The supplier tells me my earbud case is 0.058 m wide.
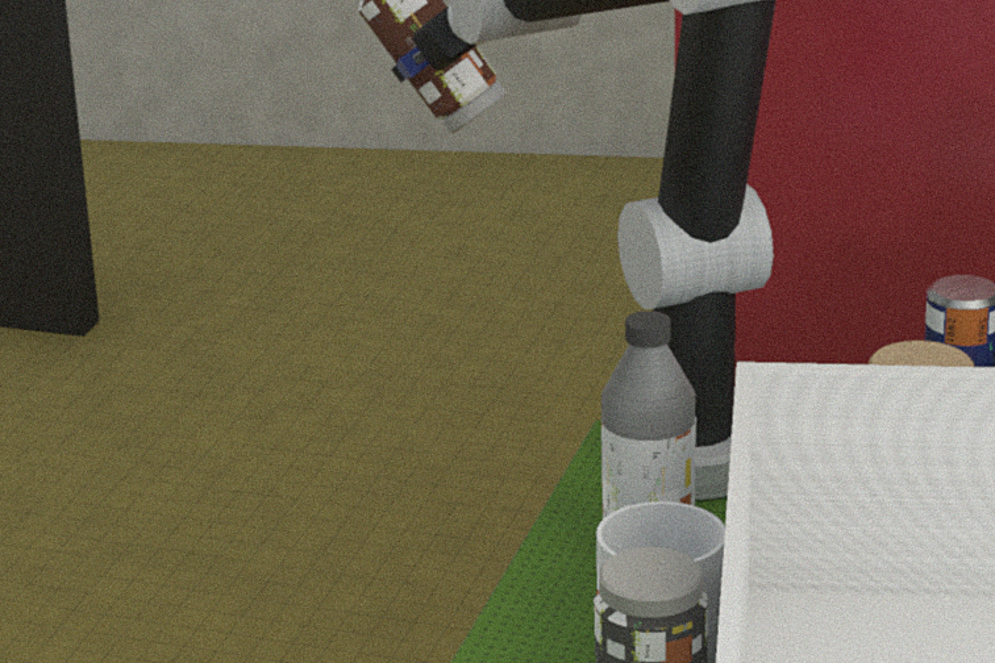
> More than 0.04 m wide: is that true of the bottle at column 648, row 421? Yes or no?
Yes
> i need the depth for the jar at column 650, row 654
The distance between the lens and the jar at column 650, row 654 is 1.59 m.
